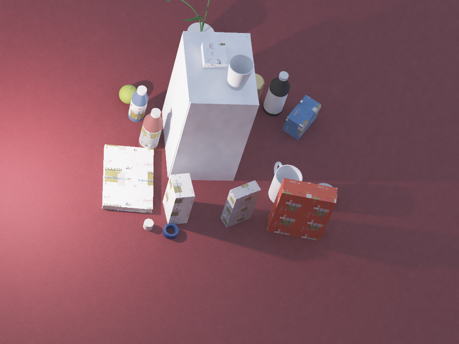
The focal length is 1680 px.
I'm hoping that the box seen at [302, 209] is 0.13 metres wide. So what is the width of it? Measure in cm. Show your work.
Depth: about 513.6 cm
Opposite edges: (273, 204), (330, 214)
Size in the image = sqrt((330 - 273)^2 + (214 - 204)^2) = 58 px
Real size = depth * size in the image / focal length = 513.6 * 58 / 1680 = 17.7 cm
